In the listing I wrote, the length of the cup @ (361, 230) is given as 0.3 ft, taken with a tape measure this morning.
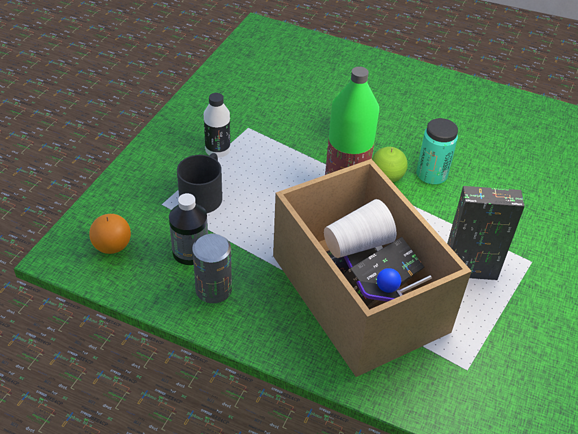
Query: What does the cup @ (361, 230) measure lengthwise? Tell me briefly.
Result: Based on your figure, 0.3 ft.
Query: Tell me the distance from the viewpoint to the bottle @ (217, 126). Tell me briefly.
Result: It's 4 ft away.
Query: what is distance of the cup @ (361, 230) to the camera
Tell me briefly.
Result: It's 3.3 ft away.
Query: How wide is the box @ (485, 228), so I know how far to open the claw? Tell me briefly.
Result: 0.3 ft wide.
